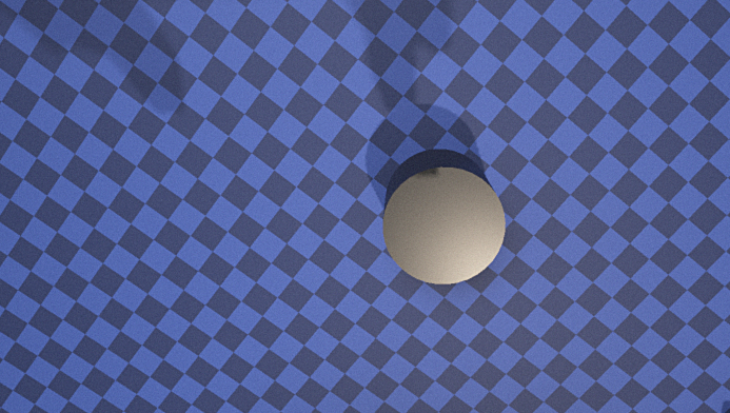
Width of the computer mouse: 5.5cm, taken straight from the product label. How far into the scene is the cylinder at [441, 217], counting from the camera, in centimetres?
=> 21.3cm
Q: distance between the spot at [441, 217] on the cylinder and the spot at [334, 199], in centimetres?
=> 5.5cm
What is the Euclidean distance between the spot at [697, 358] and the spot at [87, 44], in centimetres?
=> 28.2cm
